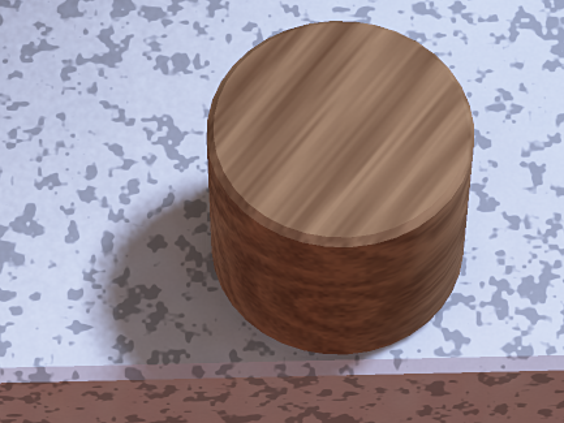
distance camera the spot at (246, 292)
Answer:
53 centimetres.
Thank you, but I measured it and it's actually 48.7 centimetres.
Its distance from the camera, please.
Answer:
48.7 centimetres.
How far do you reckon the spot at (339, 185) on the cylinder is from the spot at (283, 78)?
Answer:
2.1 centimetres.
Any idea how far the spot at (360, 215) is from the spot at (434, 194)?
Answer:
1.2 centimetres.
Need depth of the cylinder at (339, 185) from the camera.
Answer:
46.7 centimetres.
